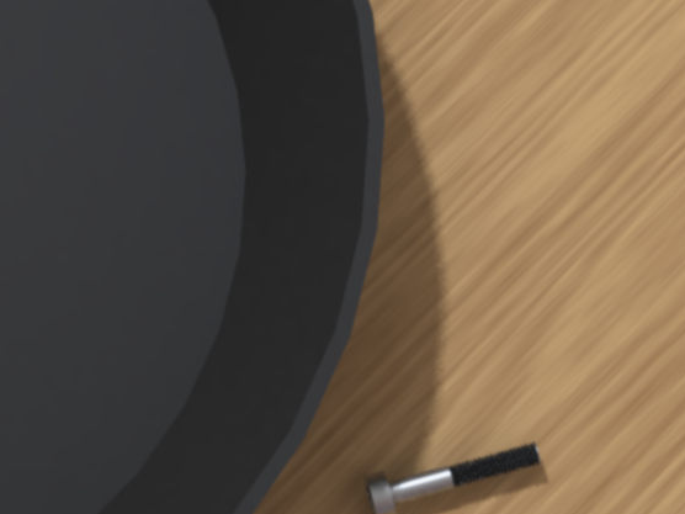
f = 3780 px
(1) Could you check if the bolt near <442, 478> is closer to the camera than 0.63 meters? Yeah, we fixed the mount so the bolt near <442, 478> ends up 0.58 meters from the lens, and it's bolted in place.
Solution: yes
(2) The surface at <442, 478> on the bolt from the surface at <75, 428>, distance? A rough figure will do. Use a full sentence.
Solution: The straight-line distance between the surface at <442, 478> on the bolt and the surface at <75, 428> is 0.06 meters.
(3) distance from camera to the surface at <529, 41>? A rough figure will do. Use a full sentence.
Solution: The range from the camera to the surface at <529, 41> is 0.6 meters.
